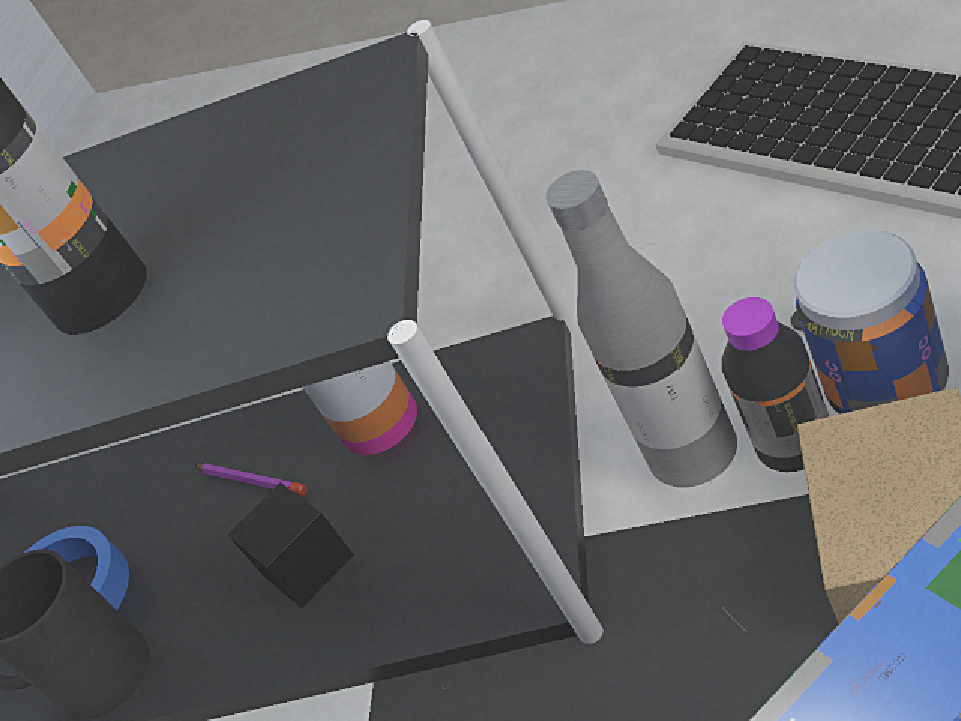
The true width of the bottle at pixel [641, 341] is 5.8cm.
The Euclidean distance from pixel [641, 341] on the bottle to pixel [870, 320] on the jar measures 13cm.
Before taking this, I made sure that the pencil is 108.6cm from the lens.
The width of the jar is 7.8cm.
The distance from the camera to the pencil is 108.6cm.
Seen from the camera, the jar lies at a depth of 84.9cm.
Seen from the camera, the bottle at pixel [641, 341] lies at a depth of 85.1cm.
